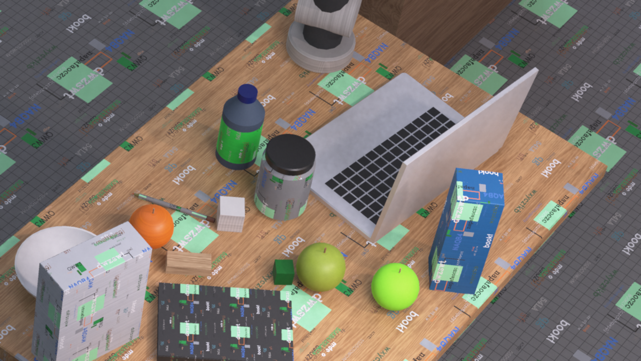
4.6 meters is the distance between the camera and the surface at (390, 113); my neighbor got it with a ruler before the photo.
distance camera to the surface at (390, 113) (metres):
4.6
